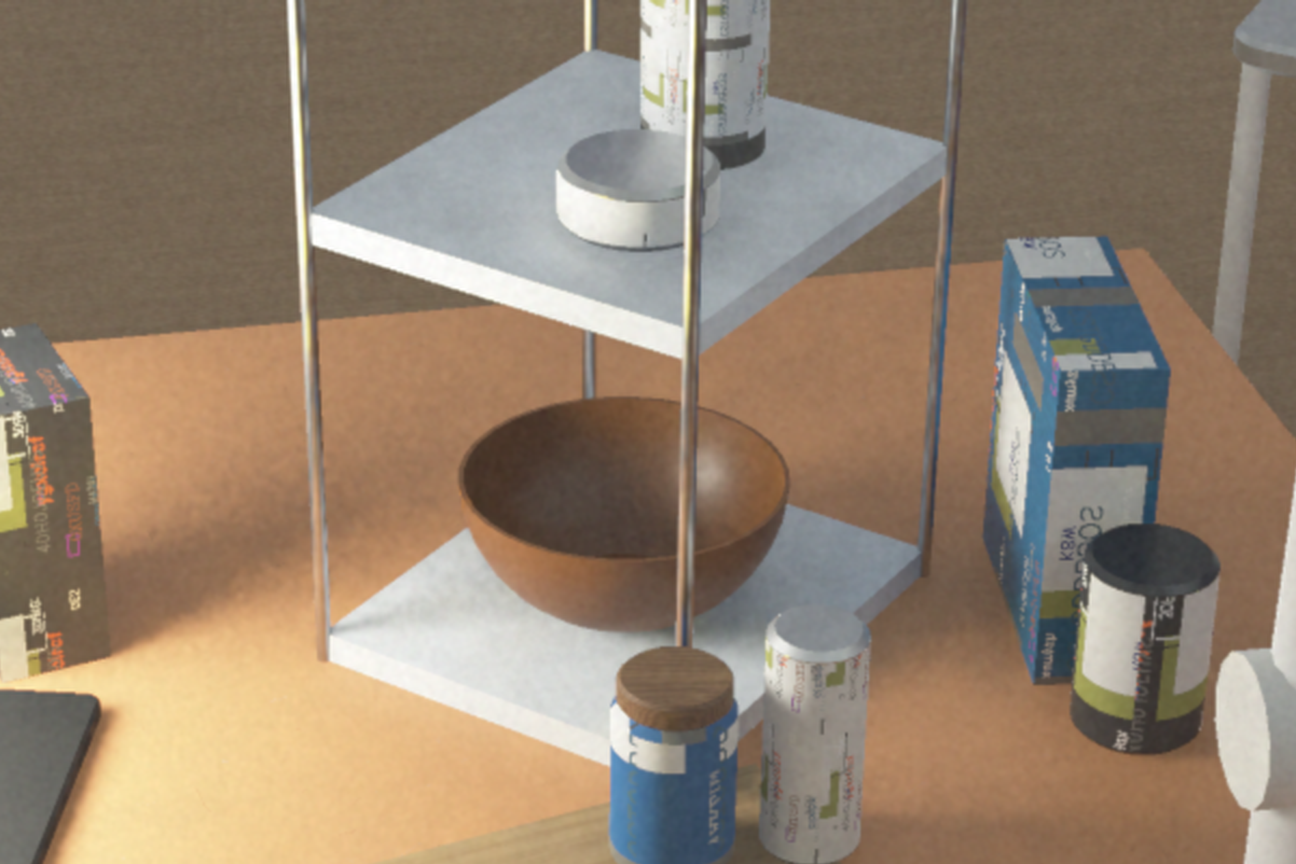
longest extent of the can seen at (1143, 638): 0.13 meters
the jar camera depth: 1.69 meters
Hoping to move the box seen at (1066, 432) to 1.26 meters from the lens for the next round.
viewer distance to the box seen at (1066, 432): 1.82 meters
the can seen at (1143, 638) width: 0.07 meters
